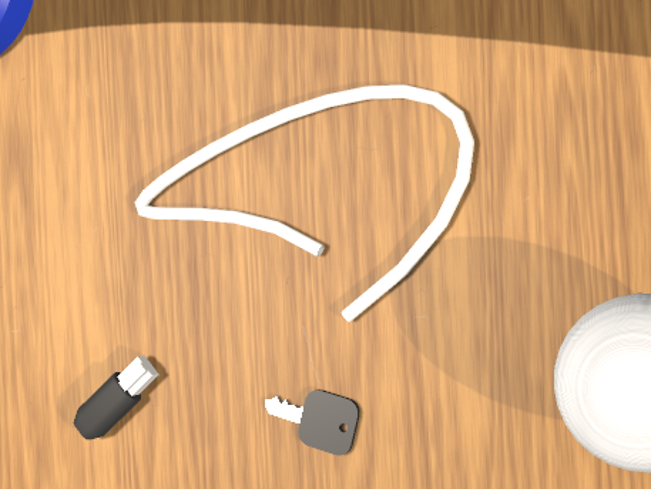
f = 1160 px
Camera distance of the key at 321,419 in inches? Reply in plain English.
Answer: Close to 20.2 in.
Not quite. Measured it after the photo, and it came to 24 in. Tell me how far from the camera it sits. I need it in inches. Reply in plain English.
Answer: That's given as 24 in.
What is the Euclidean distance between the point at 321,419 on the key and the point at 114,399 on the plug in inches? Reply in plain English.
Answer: Straight line: 4.7 in.
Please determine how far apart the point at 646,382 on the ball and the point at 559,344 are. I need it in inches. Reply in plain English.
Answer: Straight line: 3.7 in.
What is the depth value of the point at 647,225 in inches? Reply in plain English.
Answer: Depth: 21.7 in.
